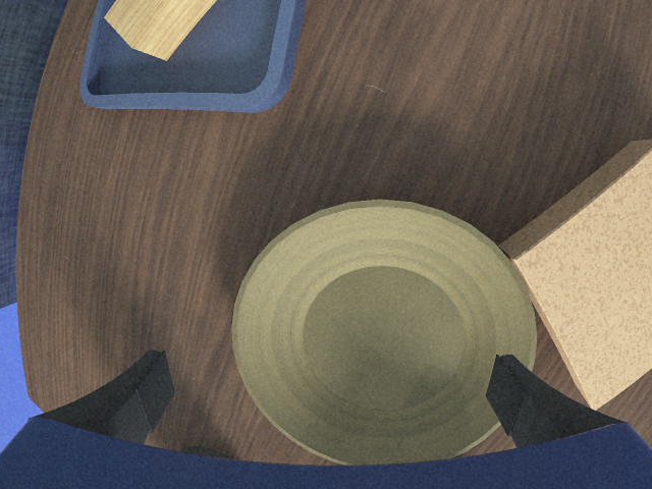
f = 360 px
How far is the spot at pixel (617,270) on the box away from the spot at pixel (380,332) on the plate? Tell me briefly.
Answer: 12.2 cm
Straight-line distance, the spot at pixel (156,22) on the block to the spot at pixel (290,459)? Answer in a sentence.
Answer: The distance is about 28 cm.
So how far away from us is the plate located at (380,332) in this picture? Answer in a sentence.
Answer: I'd say 18.1 cm.
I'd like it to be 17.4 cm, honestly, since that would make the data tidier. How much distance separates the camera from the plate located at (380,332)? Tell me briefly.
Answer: 18.1 cm, roughly.
